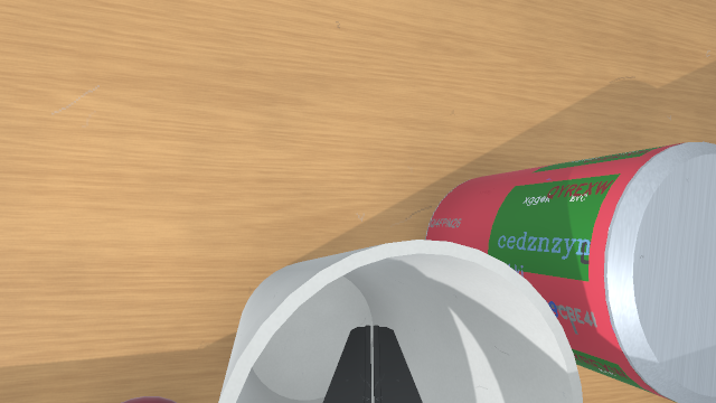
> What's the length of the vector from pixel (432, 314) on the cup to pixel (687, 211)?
Approx. 8 cm
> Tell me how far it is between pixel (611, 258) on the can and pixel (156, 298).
Approx. 15.9 cm
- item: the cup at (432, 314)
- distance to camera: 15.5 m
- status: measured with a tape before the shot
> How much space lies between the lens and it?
I think there's been a mix-up: it looks like 15.5 cm, not 15.5 m.
